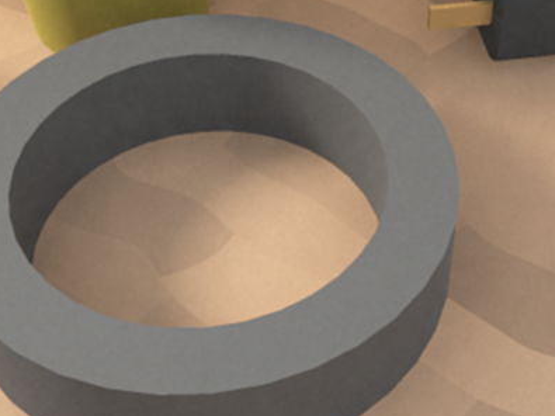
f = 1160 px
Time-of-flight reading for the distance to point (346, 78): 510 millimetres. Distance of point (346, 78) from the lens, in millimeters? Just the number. 510
